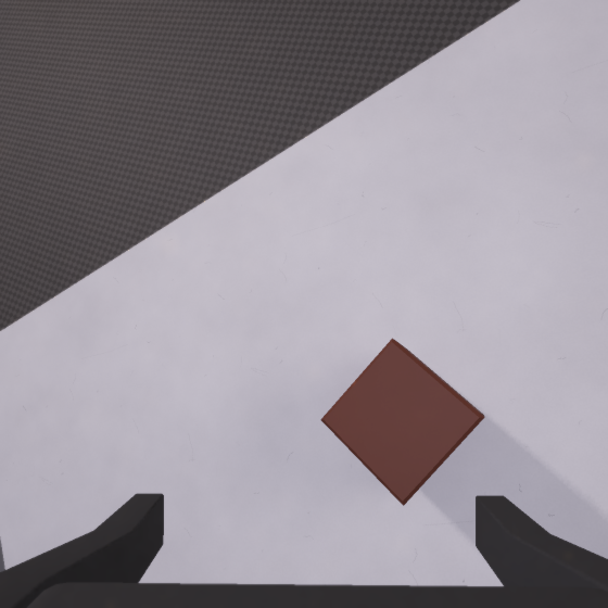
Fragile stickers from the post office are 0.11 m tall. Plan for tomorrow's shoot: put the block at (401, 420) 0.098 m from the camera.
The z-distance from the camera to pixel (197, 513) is 0.258 m.
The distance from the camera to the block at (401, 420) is 0.184 m.
